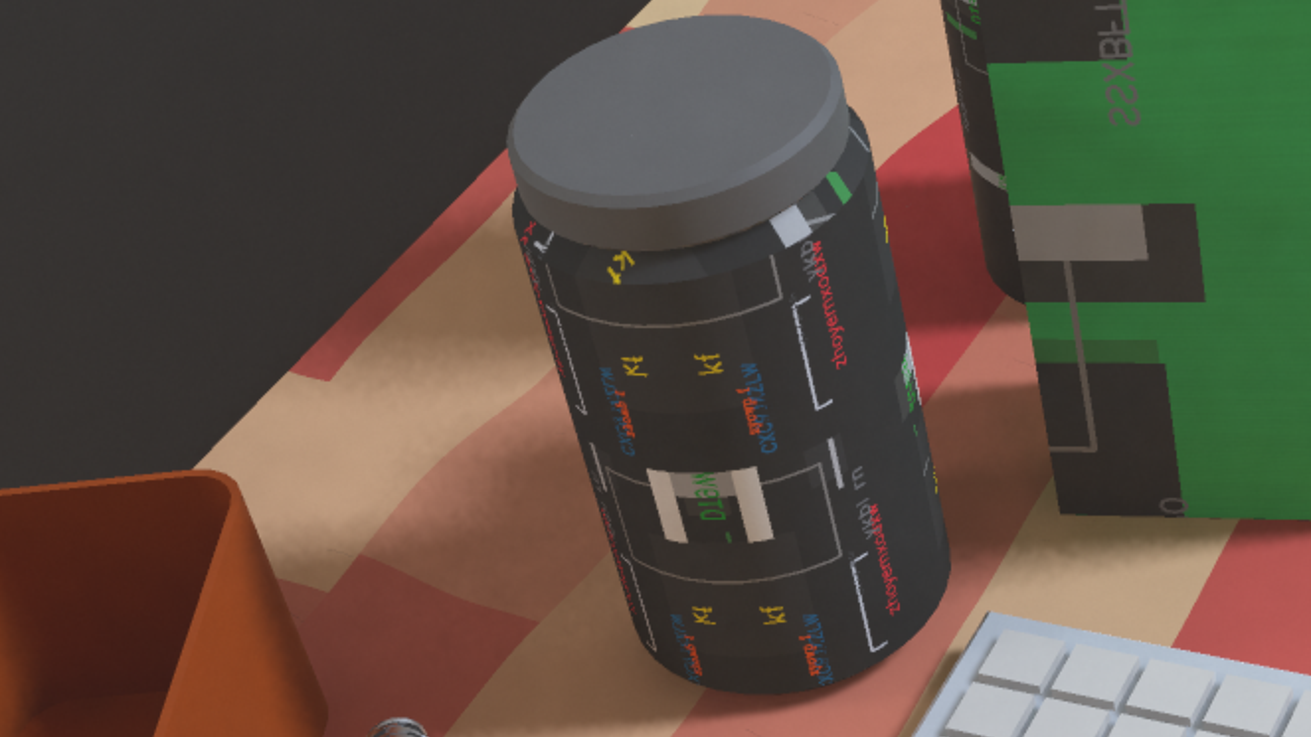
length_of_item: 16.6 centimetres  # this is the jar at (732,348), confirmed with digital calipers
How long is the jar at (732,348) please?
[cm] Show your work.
Physical size ≈ 16.6 cm (your figure)
Answer: 16.6 cm
